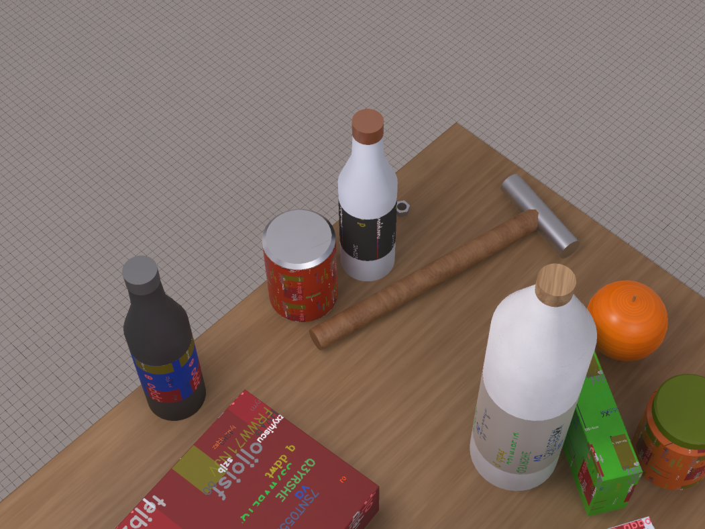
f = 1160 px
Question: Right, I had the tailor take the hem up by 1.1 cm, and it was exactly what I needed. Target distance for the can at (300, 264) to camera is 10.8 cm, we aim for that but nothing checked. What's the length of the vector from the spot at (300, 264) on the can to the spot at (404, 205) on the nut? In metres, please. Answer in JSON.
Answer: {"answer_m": 0.213}

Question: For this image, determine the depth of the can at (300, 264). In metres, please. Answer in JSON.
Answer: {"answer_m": 1.144}

